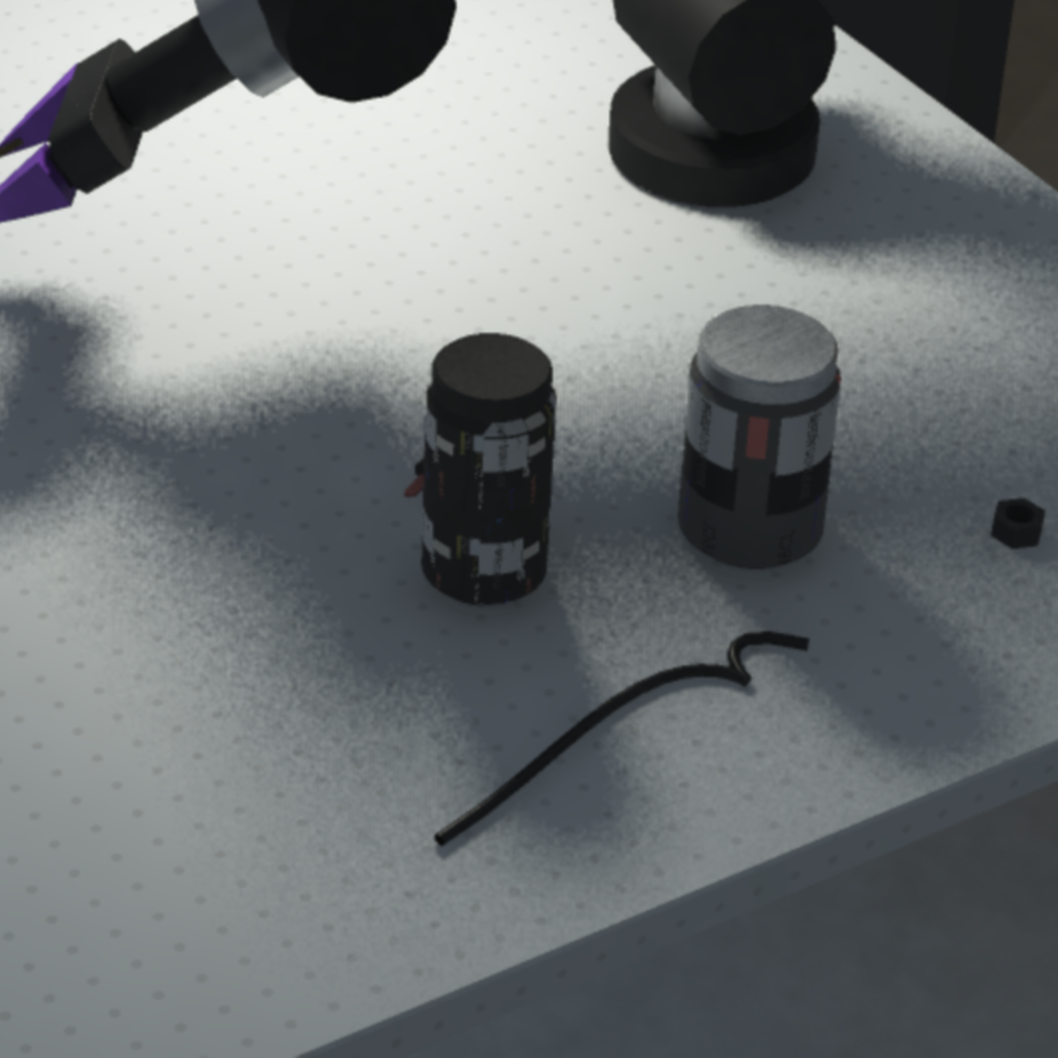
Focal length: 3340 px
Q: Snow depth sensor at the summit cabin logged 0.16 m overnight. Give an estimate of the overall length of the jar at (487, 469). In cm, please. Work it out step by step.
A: Depth ~ 172.7 cm
Edge pixels: (485, 604), (492, 334)
Span in the image = sqrt((492 - 485)**2 + (604 - 334)**2) = 270 px
Real span = depth * span in the image / focal length = 172.7 * 270 / 3340 = 14.0 cm
